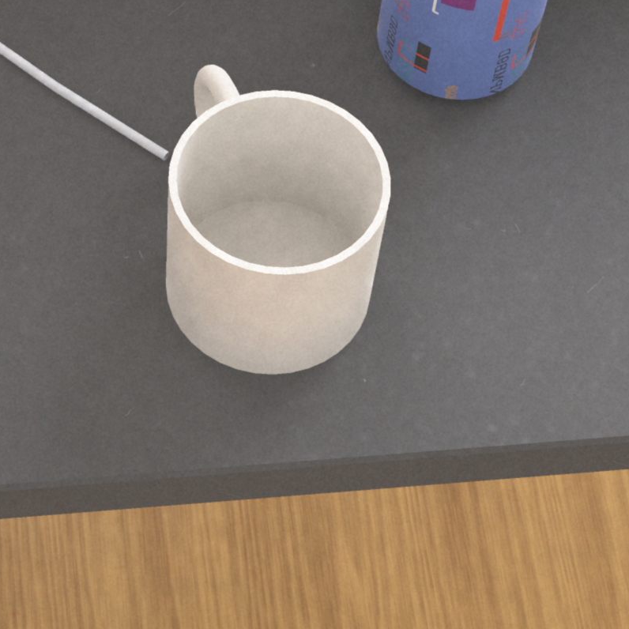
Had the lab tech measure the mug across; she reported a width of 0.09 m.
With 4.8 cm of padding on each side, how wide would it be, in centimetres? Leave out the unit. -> 18.6
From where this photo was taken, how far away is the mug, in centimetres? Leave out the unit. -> 90.3
